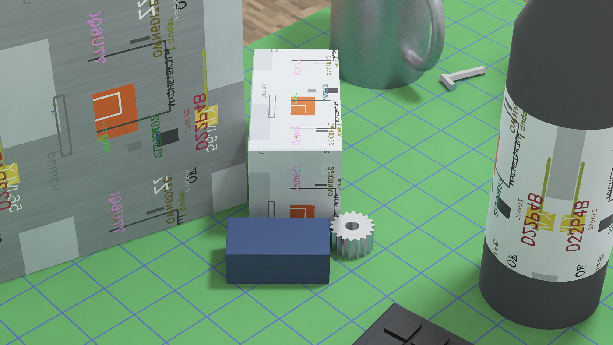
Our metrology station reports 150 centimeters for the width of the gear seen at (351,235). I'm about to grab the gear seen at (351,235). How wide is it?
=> Roughly 2.8 centimeters. The 150 centimeters figure must have the wrong number or unit.
